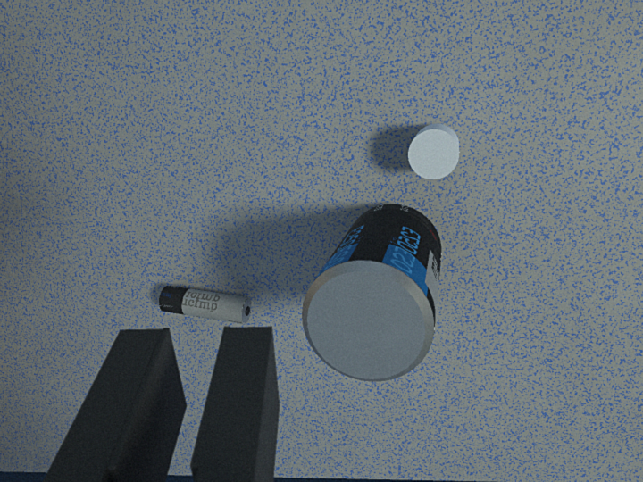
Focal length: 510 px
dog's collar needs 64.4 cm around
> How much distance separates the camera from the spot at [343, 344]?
It's about 25.3 cm away.
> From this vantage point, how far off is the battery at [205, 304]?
39 cm.
